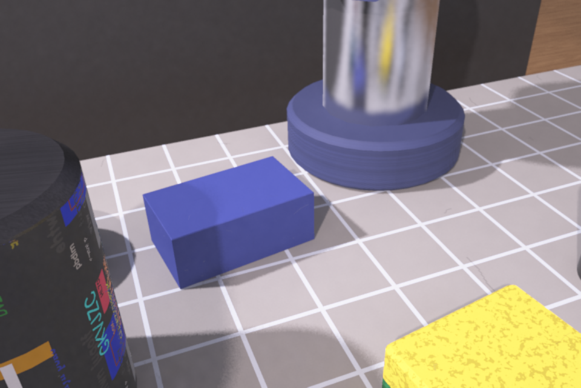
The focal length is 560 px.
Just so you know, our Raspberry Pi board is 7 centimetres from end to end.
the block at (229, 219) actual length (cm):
9
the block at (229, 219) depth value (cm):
28
